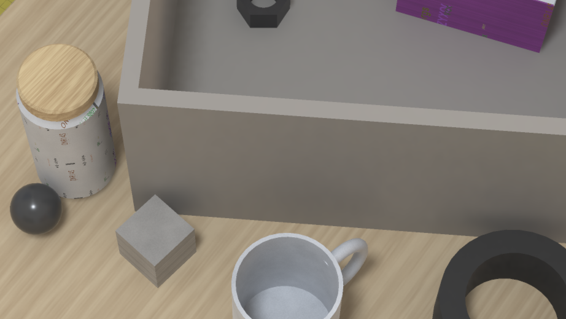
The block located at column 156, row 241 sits 111.2 centimeters from the camera.
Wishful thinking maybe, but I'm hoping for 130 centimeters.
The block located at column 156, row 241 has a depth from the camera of 111.2 centimeters.
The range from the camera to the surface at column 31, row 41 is 123.9 centimeters.
